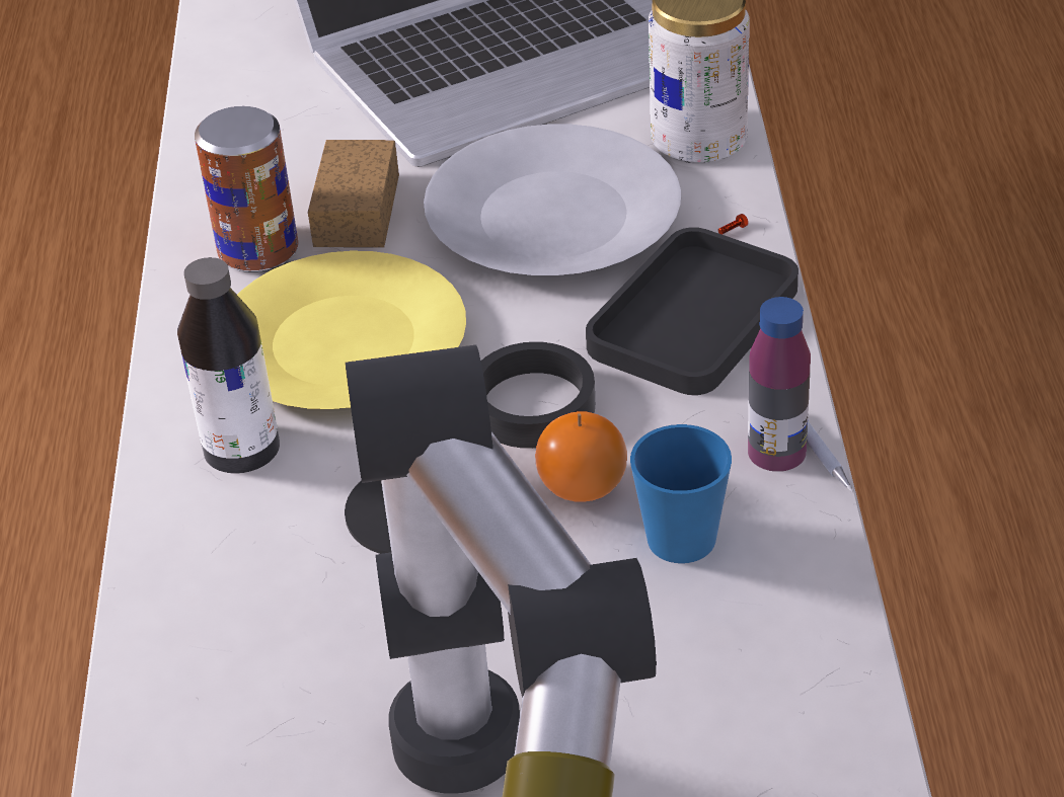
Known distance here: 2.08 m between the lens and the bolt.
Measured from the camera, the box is 2.06 m away.
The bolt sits 2.08 m from the camera.
